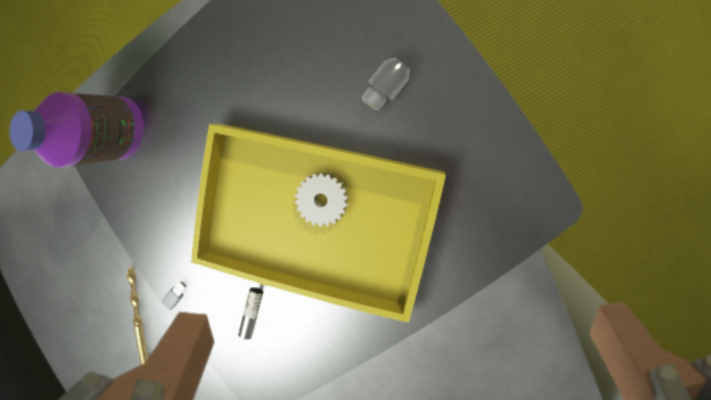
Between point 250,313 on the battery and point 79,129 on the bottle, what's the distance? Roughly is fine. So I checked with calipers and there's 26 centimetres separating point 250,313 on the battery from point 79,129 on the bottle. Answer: 26 centimetres
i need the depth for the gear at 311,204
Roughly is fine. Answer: 44 centimetres
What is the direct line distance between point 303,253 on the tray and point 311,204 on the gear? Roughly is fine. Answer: 6 centimetres
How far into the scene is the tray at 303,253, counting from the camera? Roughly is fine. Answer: 46 centimetres
